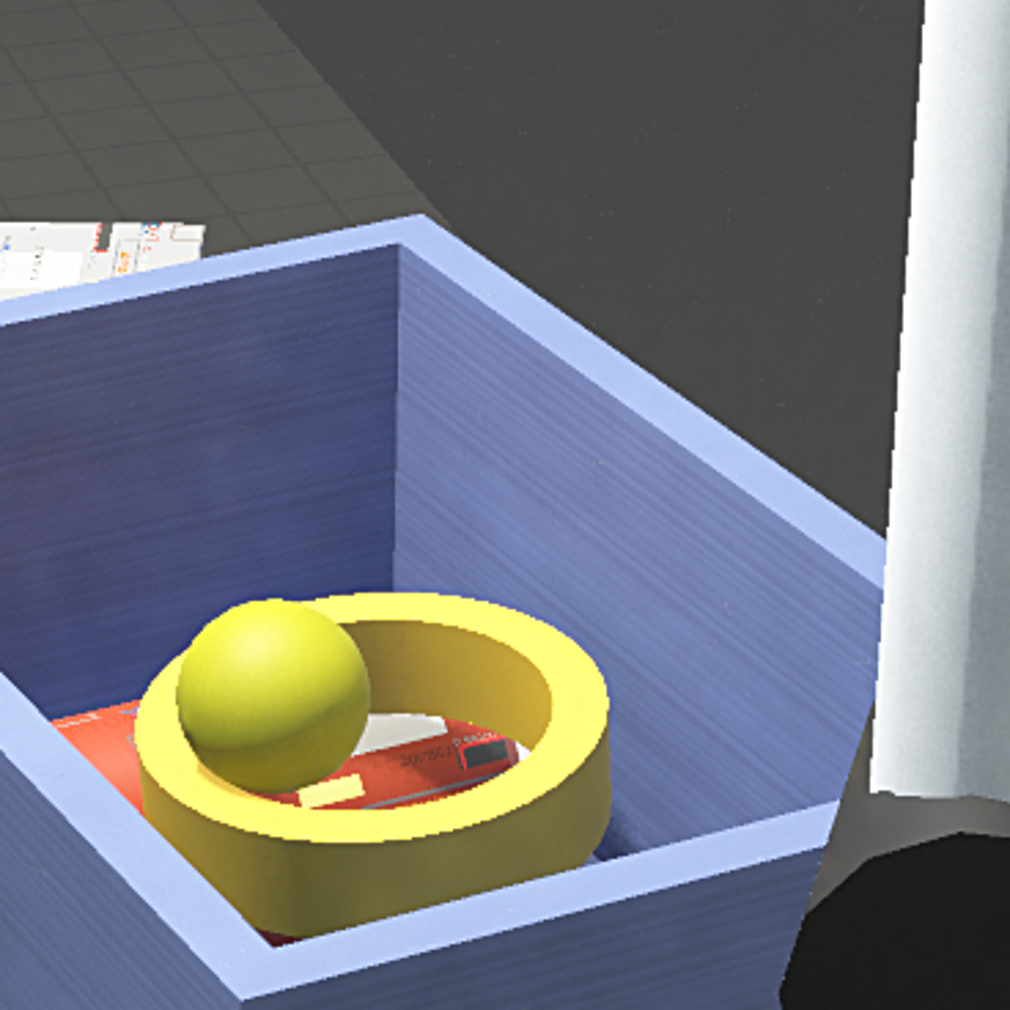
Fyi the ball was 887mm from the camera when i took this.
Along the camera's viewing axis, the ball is 887mm out.
